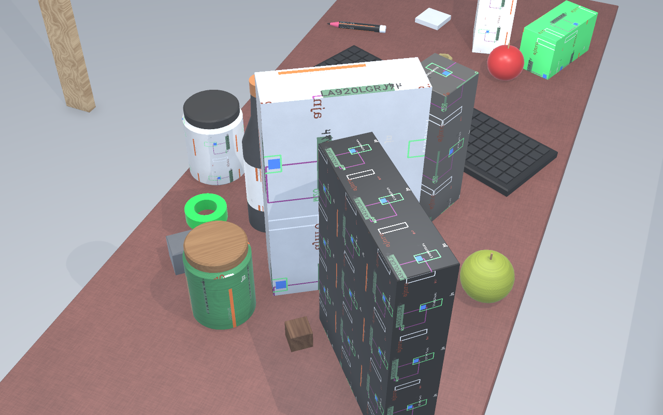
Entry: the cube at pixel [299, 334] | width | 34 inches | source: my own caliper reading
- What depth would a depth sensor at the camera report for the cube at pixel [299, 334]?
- about 36.4 inches
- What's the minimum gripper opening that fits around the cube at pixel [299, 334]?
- I think there's been a mix-up: it looks like 1.2 inches, not 34 inches.
